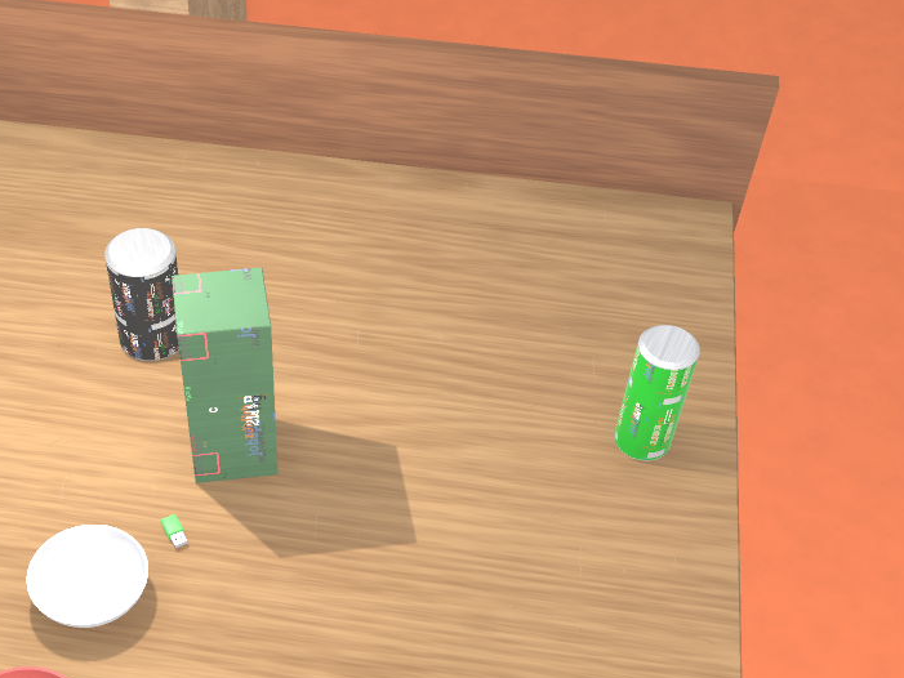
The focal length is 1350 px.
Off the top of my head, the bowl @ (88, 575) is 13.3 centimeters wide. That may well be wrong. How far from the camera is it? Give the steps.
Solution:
Actual size ~ 10.2 cm
Opposite edges: (27, 576), (147, 576)
Apparent size = 147 - 27 = 120 px
Depth = focal length * actual size / apparent size = 1350 * 10.2 / 120 = 114.7 cm
